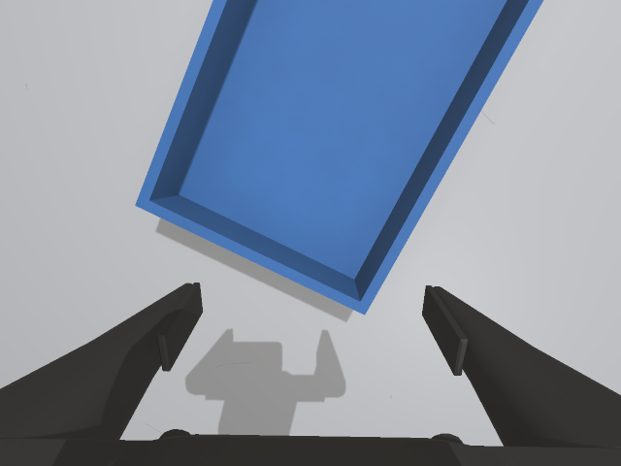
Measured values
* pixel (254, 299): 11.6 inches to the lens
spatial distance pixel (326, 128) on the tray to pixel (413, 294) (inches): 6
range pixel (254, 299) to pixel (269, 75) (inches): 7
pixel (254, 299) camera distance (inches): 11.6
